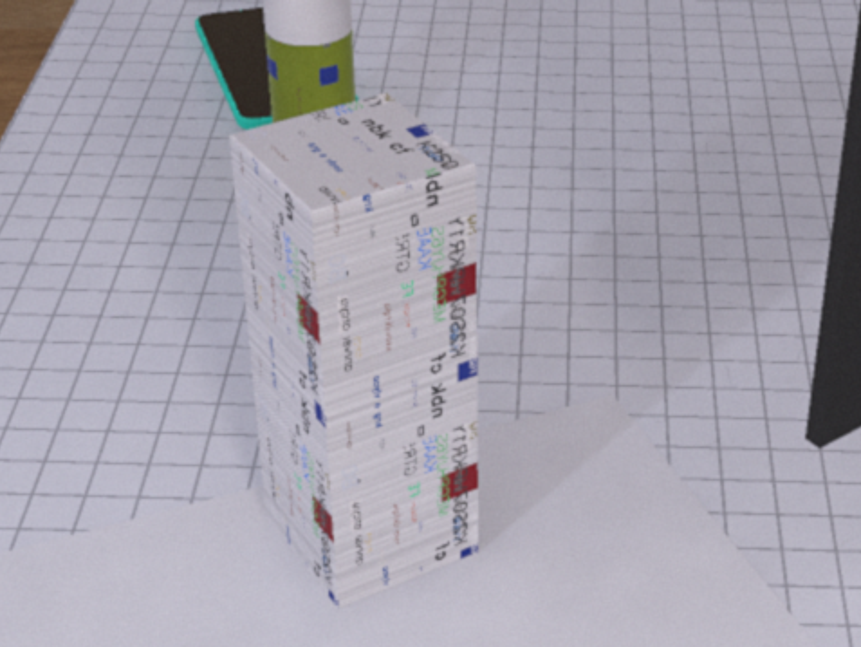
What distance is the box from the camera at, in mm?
726
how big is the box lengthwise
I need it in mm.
209
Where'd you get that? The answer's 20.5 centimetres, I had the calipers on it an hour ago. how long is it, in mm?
205
